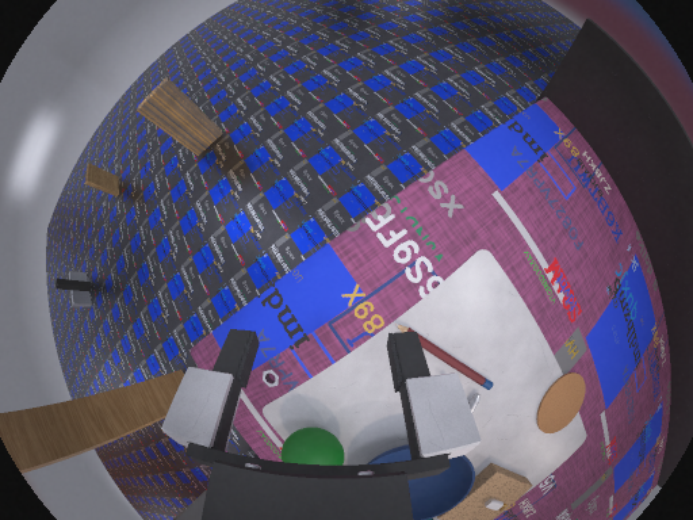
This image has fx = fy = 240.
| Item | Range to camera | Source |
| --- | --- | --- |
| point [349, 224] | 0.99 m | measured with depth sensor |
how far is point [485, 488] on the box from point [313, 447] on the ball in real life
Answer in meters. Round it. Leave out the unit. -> 0.21
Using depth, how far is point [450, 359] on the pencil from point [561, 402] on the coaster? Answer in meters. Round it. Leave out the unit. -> 0.18
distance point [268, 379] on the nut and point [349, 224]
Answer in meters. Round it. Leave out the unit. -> 0.82
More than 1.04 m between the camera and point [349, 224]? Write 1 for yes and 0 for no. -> 0
